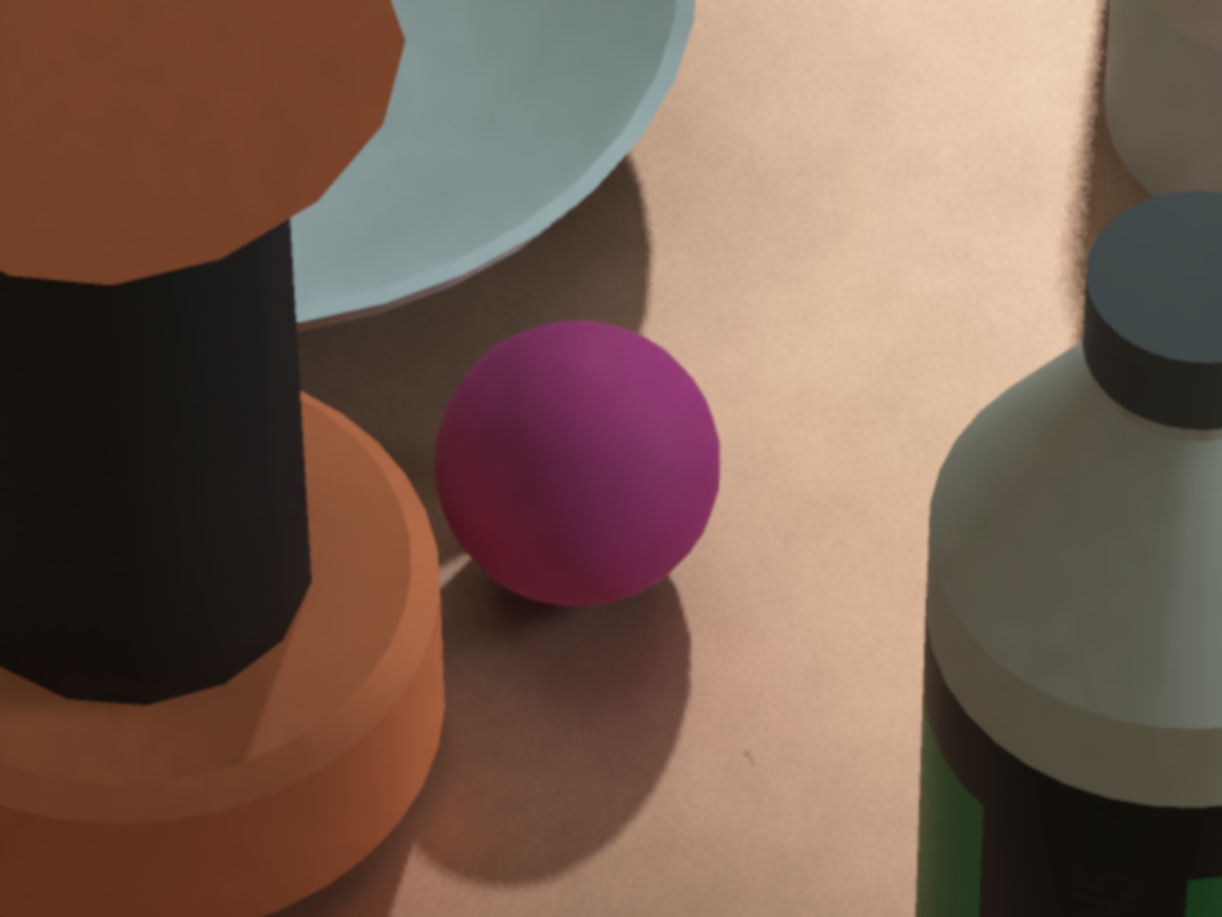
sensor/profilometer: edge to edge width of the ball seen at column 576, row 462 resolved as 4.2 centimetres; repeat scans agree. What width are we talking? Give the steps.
Actual size = 4.2 cm (as stated)
So the width is 4.2 cm.
